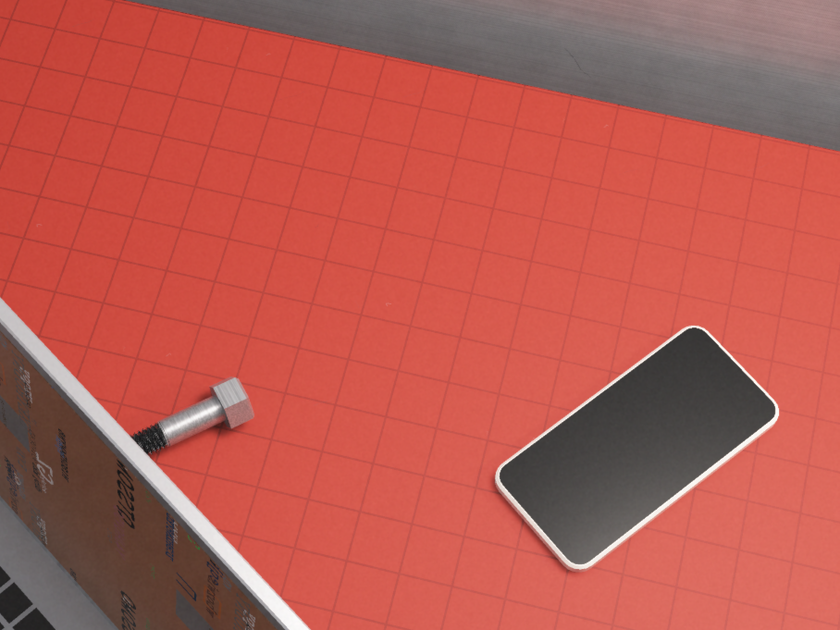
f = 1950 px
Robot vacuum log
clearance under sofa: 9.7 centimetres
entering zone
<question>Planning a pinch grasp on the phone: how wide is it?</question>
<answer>about 7.5 centimetres</answer>
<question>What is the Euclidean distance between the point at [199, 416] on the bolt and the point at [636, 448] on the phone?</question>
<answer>about 24.1 centimetres</answer>
